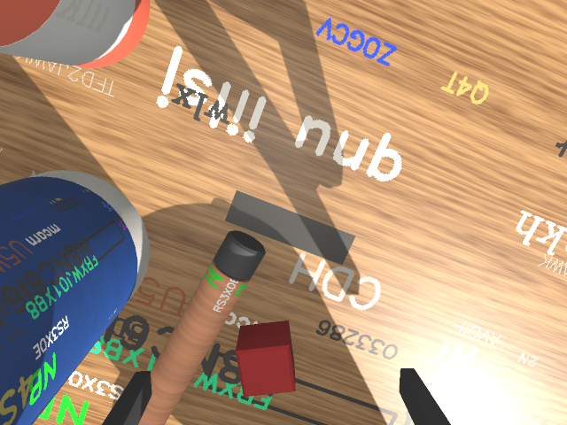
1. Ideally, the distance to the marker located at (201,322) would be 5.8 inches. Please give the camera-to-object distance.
6.3 inches
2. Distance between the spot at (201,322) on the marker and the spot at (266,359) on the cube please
1.1 inches
